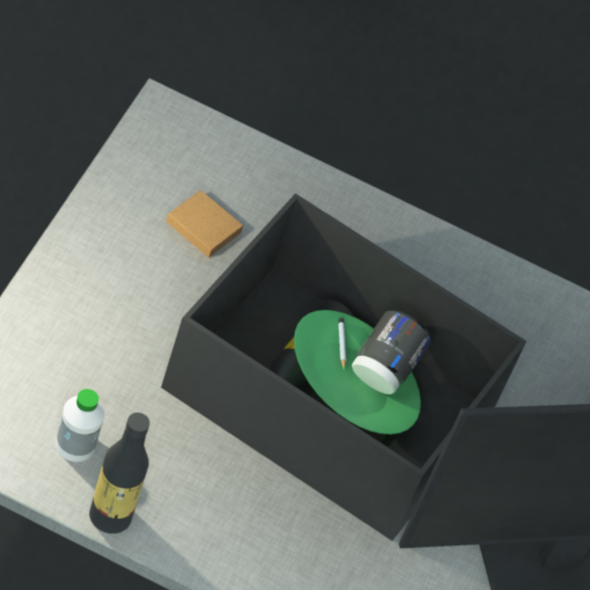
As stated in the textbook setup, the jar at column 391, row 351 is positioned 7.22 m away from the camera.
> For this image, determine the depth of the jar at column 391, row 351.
7.22 m.
